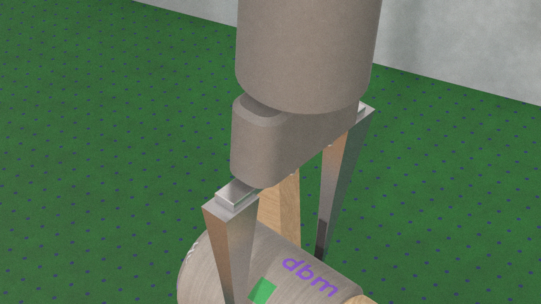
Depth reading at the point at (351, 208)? about 2347 millimeters
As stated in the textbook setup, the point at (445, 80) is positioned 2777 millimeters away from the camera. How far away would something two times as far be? 5554 millimeters
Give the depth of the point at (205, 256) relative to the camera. about 634 millimeters
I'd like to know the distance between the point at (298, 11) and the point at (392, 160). about 2055 millimeters
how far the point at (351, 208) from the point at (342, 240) about 115 millimeters
